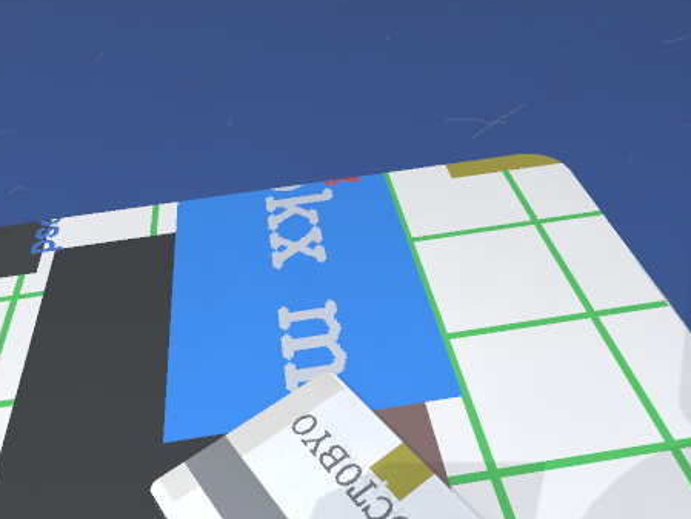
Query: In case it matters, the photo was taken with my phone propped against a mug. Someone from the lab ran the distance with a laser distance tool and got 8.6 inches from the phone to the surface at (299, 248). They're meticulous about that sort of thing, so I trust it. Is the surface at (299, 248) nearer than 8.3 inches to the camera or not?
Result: No
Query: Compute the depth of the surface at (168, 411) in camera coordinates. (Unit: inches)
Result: Approx. 6.7 inches
